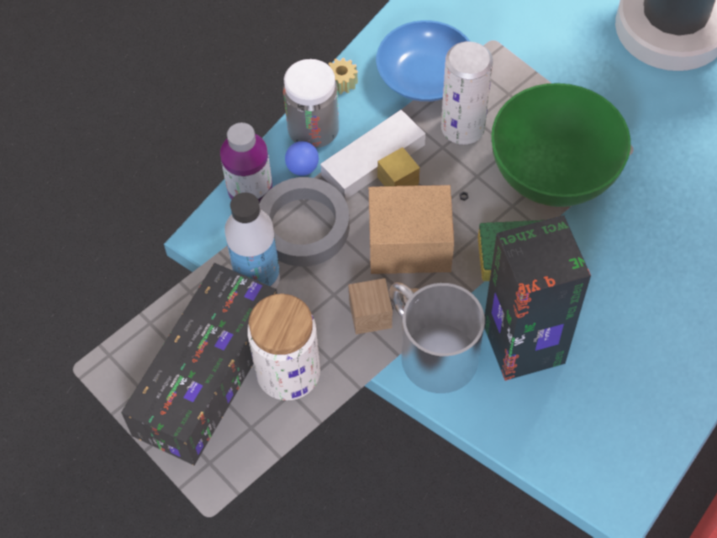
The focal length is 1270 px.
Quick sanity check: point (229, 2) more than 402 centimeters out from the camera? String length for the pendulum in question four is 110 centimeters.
Nope.
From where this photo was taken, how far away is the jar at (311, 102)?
144 centimeters.
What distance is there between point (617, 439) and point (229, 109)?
130 centimeters.
